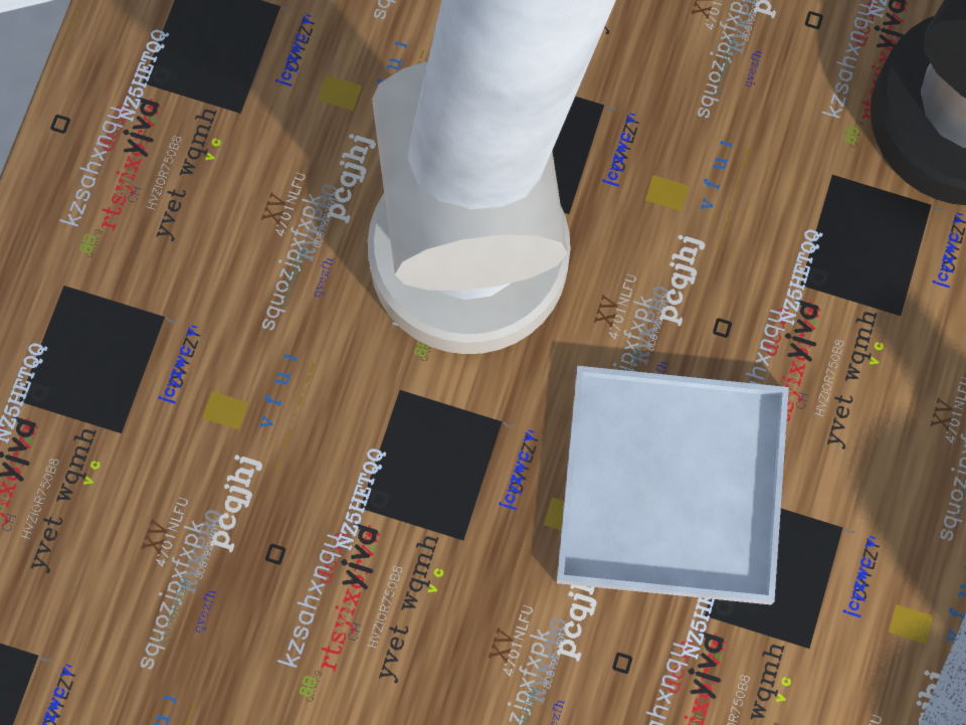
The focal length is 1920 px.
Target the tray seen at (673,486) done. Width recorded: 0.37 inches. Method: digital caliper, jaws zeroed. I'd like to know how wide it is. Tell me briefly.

It looks closer to 5 inches, so I'd double-check that 0.37 inches.

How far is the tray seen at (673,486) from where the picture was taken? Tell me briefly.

45.1 inches, roughly.

